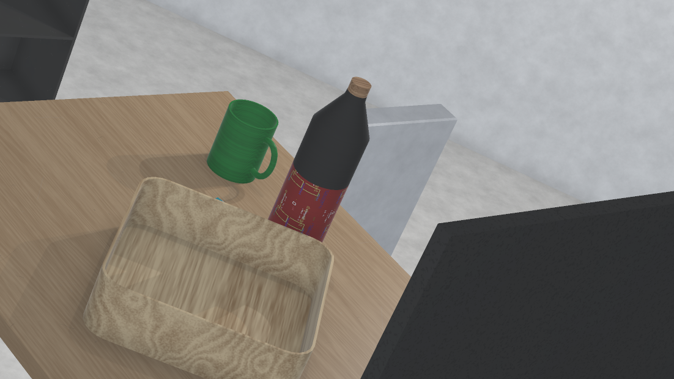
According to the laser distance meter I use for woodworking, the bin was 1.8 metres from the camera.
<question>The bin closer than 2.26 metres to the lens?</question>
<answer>Yes</answer>
